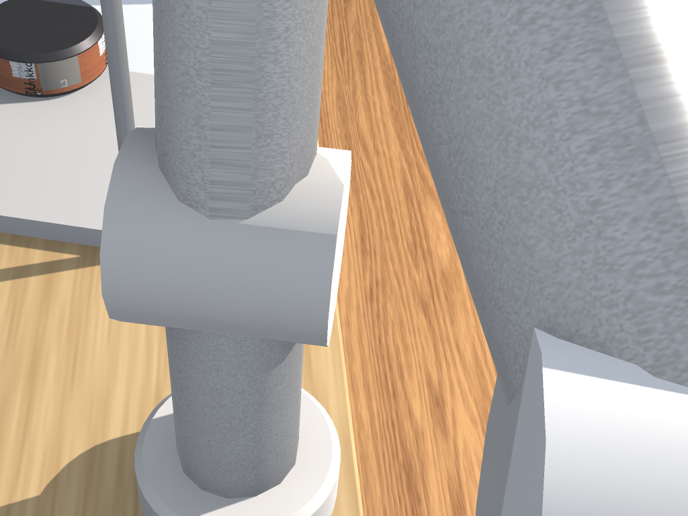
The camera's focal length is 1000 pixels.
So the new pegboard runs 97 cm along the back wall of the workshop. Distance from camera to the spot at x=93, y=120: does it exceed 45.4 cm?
Yep
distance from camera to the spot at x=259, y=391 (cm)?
Roughly 39.7 cm
